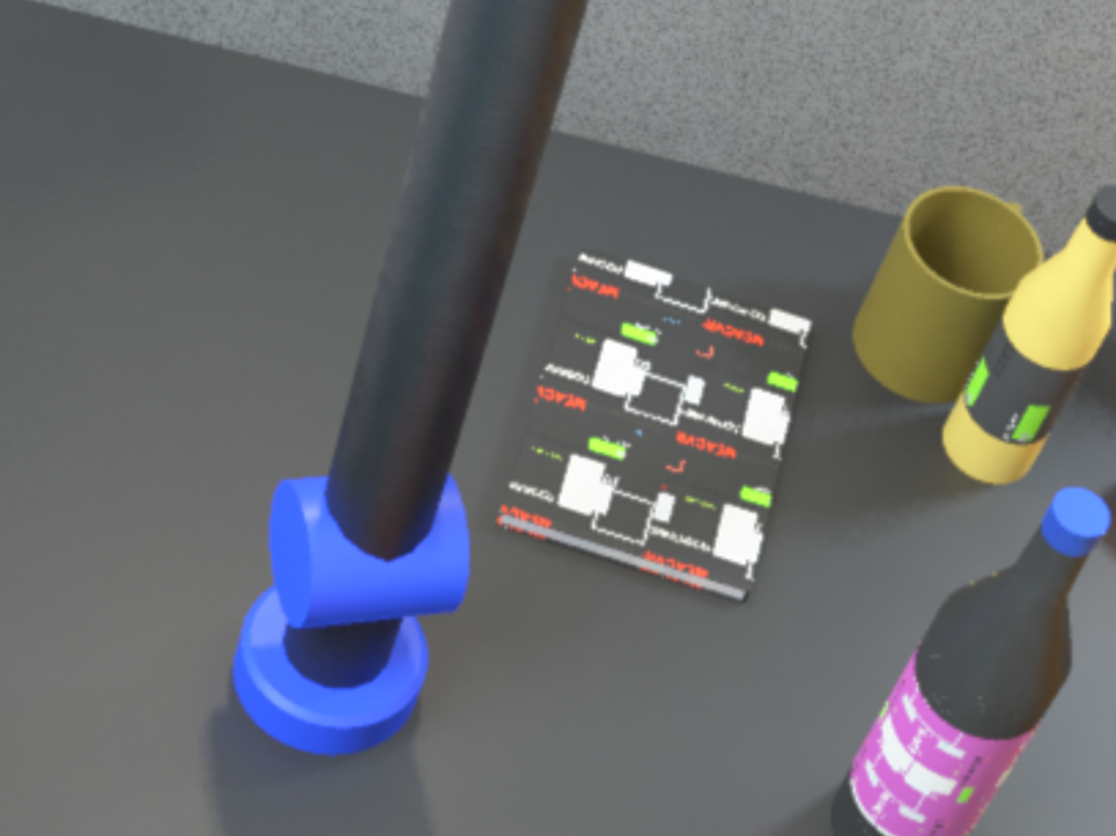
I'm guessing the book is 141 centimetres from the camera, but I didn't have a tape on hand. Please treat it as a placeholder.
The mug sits 194 centimetres from the camera.
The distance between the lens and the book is 189 centimetres.
